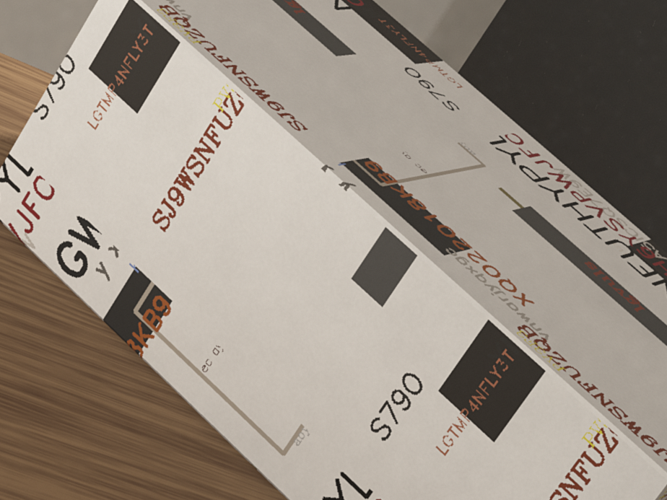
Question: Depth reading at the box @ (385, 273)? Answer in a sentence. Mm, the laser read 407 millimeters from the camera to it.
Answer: The depth is 407 millimeters.

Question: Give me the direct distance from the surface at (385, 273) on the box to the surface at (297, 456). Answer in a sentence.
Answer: It comes to 36 millimeters.

